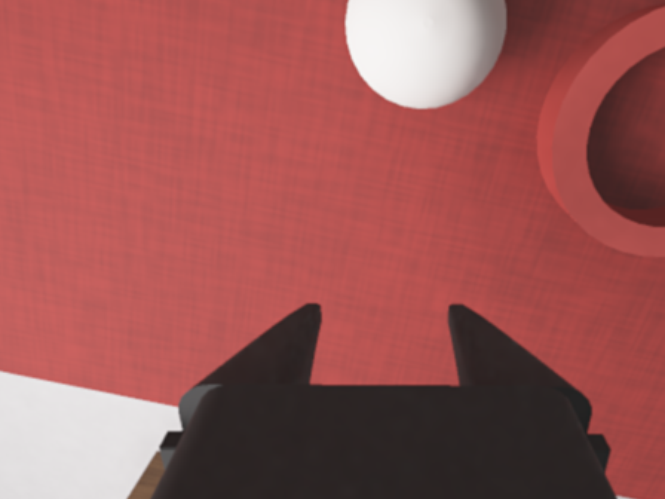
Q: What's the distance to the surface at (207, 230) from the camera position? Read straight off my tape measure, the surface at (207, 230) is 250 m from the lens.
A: About 249 millimeters, going by the photo. Is 250 m a typo?
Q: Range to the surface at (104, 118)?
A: Approx. 232 millimeters
